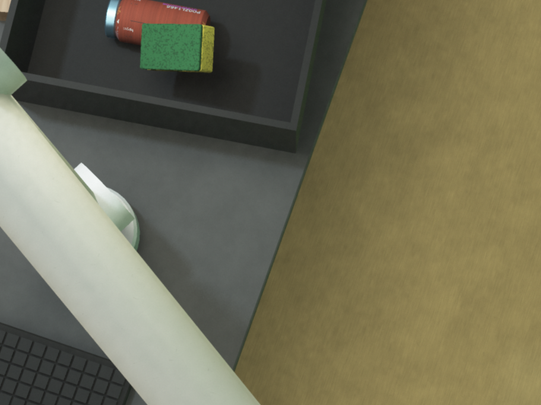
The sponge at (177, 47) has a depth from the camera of 1.494 m.
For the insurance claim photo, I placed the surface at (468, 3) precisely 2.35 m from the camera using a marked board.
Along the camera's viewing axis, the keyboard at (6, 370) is 1.533 m out.
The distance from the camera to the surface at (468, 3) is 2.35 m.
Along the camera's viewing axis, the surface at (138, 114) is 1.563 m out.
